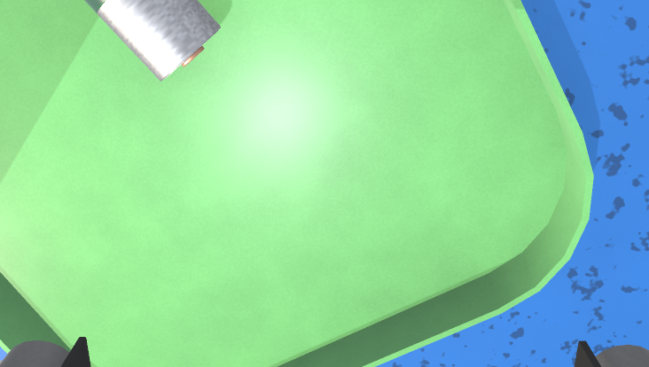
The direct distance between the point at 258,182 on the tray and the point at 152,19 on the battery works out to 7.2 centimetres.
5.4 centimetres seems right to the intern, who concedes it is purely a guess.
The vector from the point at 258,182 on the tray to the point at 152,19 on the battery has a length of 7.2 centimetres.
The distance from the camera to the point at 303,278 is 25.8 centimetres.
